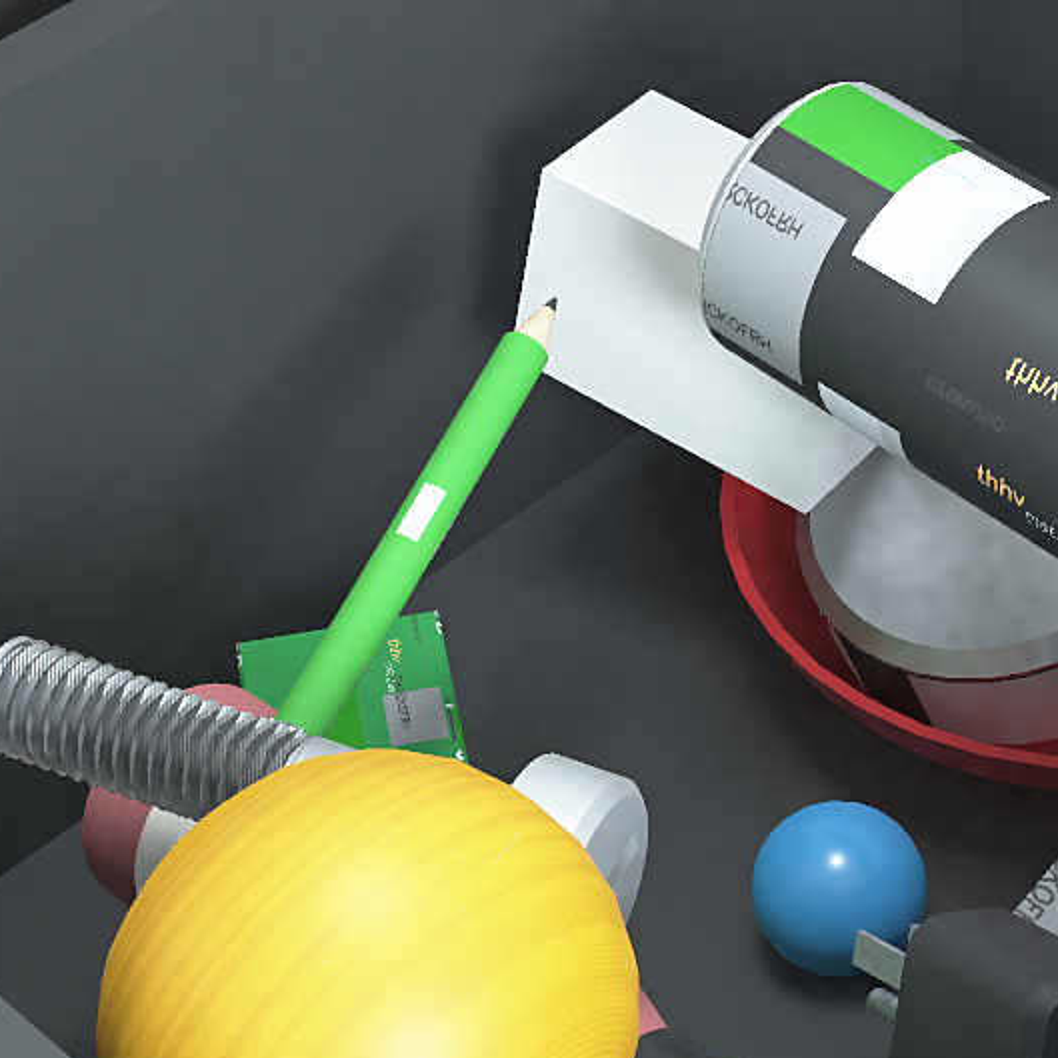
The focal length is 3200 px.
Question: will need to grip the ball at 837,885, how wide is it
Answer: I'd put it at 33 mm.

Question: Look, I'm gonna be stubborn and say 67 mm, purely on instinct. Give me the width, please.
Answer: Roughly 33 mm.

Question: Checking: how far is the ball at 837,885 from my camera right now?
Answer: Roughly 602 mm from the viewpoint.

